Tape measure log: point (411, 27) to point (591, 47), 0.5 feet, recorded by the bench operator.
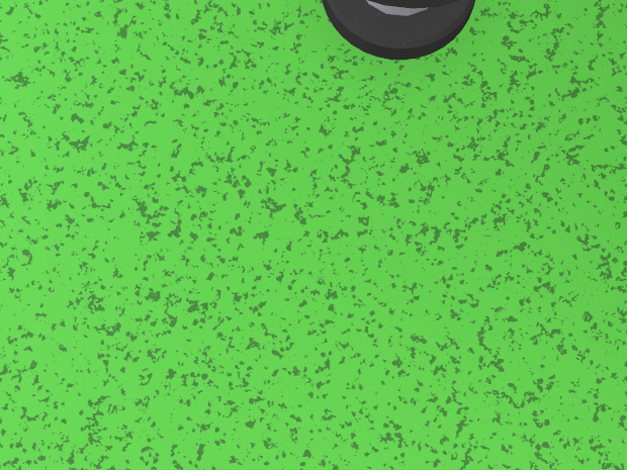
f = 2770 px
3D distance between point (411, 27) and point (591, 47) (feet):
0.5
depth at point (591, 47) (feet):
7.4
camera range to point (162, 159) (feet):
7.3
